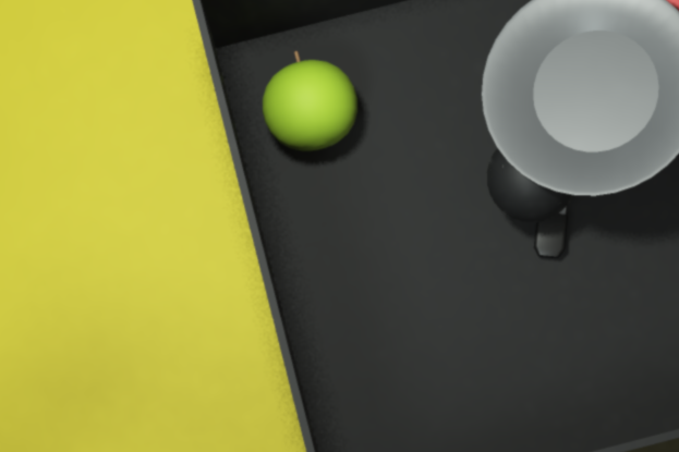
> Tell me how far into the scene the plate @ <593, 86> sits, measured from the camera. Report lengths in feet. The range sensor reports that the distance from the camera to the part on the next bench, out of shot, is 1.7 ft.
6 ft
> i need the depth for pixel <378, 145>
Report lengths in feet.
6 ft
